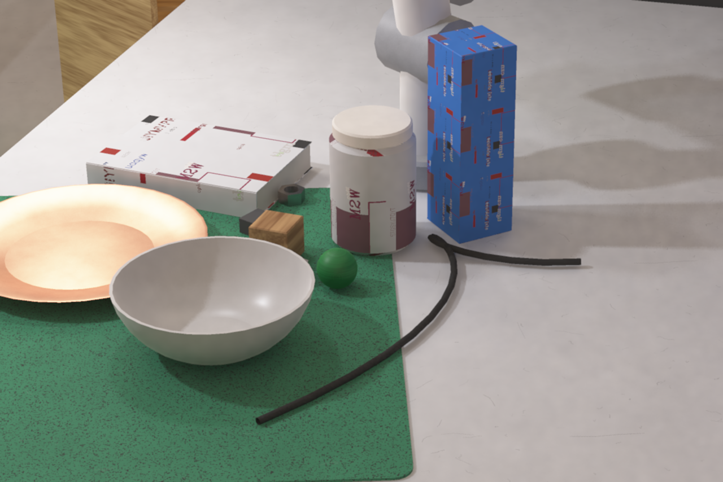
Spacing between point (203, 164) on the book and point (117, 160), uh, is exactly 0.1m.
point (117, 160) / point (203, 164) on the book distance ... 0.1m
